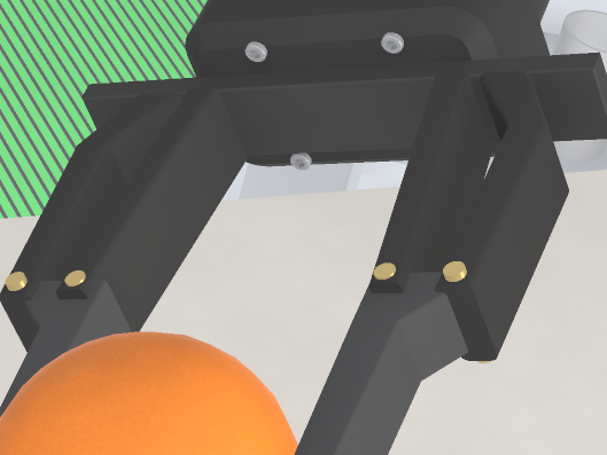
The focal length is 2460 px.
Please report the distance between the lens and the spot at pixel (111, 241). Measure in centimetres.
53
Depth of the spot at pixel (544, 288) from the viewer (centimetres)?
87.1
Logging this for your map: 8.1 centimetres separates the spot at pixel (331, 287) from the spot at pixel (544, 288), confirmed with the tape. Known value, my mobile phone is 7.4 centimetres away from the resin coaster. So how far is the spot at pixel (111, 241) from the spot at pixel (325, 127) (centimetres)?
6.1
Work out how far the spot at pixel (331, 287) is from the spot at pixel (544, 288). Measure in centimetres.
8.1
